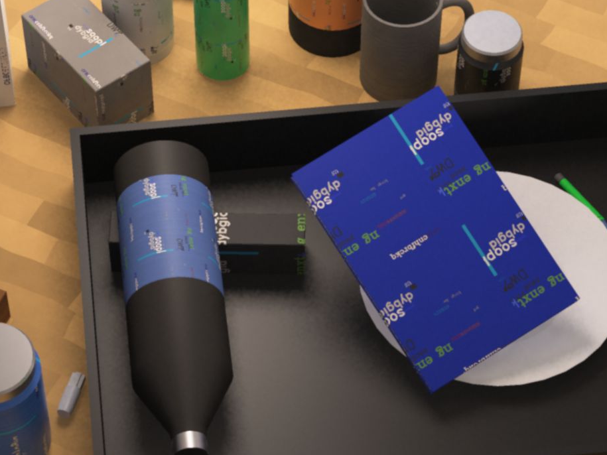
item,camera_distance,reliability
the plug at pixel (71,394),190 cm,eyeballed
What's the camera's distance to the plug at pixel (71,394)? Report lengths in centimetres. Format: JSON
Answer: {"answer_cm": 198}
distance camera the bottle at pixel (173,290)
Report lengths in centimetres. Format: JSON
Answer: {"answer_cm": 196}
